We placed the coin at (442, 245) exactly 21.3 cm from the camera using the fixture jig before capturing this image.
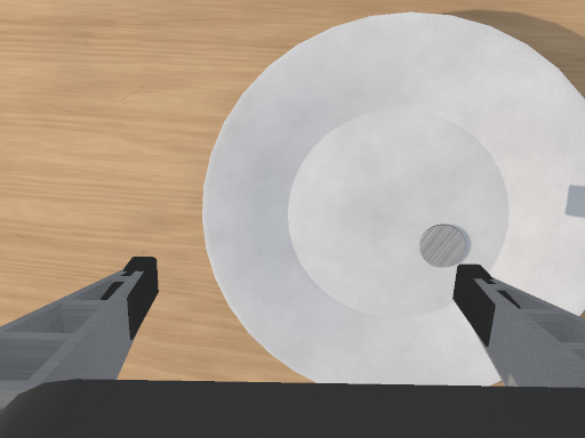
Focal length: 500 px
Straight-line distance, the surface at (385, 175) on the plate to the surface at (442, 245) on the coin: 3.9 cm.
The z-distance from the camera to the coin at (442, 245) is 21.3 cm.
